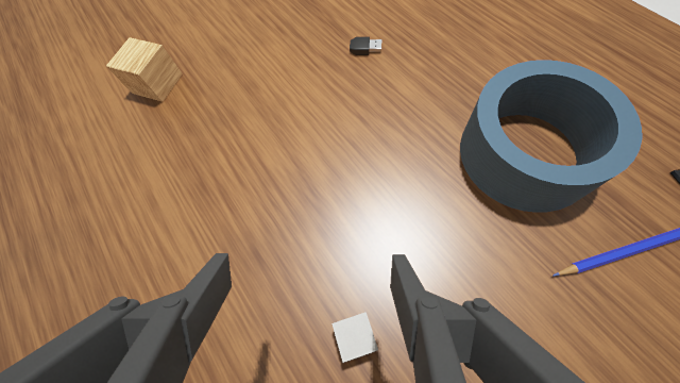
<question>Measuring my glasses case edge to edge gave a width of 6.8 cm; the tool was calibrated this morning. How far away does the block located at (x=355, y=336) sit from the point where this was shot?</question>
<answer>Around 19.8 cm.</answer>
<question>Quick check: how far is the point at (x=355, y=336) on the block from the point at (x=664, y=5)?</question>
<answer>Around 170.5 cm.</answer>
